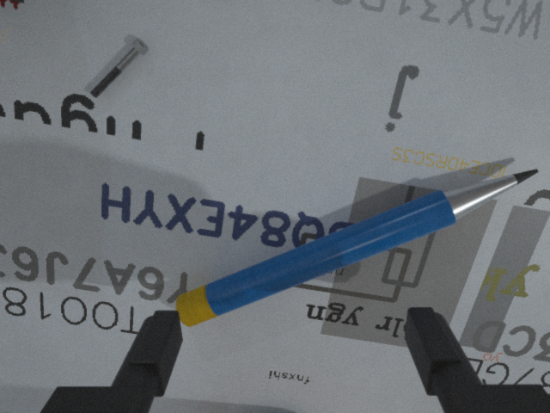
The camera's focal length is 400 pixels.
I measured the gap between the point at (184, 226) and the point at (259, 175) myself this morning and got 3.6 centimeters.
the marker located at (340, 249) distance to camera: 14.3 centimeters
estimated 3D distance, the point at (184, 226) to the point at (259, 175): 3.6 centimeters
